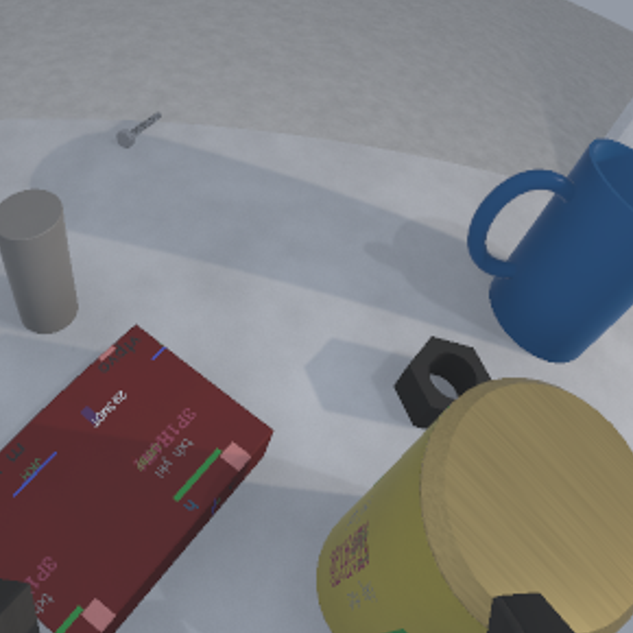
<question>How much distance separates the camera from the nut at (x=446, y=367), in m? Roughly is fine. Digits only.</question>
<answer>0.27</answer>
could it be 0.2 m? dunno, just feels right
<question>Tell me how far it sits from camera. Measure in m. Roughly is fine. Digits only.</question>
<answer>0.27</answer>
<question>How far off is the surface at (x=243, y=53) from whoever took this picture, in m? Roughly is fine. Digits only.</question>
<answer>2.05</answer>
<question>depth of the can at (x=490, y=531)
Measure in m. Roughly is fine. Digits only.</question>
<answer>0.11</answer>
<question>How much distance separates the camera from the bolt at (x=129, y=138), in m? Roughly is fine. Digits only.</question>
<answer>0.32</answer>
